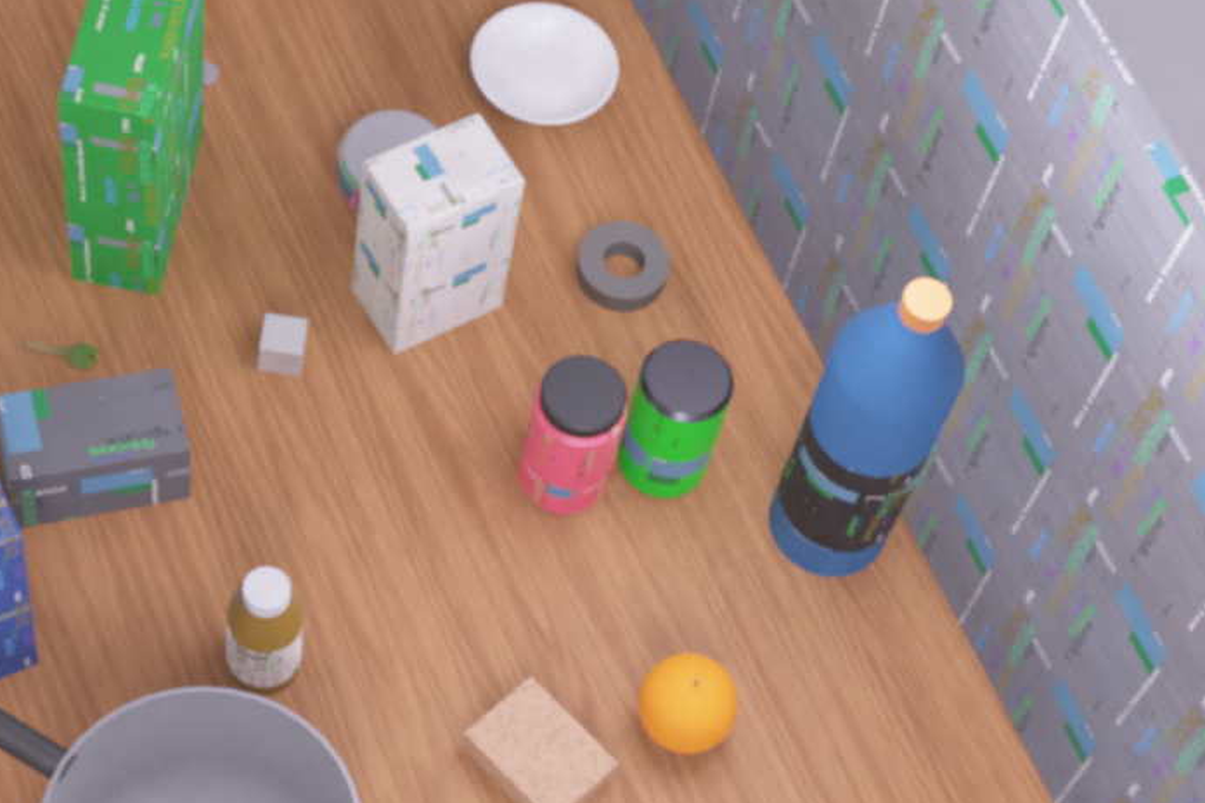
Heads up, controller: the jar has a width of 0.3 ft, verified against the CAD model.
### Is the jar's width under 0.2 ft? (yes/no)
no

